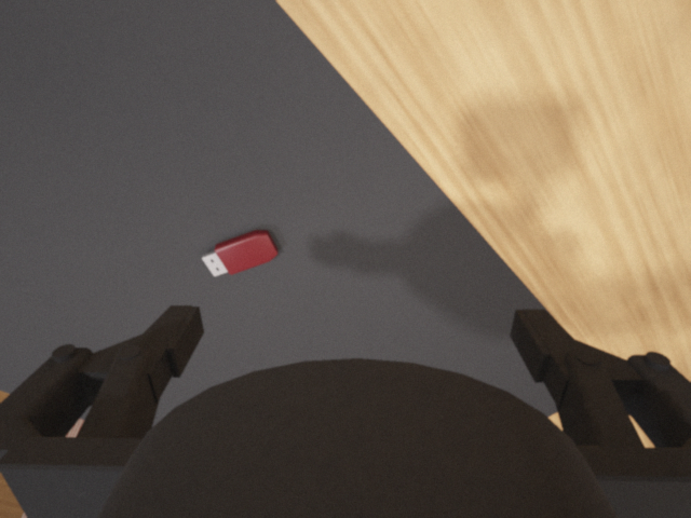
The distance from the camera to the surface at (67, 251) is 21.9 cm.
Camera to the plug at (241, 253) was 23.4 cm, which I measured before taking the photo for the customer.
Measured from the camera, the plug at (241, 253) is 23.4 cm away.
